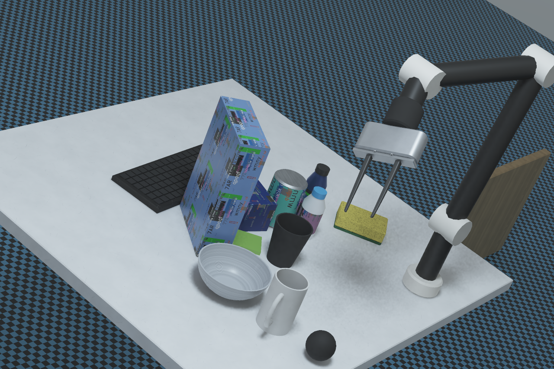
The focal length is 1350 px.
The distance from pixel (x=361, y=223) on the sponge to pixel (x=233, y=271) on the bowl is 0.4 m.
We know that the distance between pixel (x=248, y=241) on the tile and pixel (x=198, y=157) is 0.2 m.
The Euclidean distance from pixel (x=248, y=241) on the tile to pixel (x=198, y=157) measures 0.2 m.
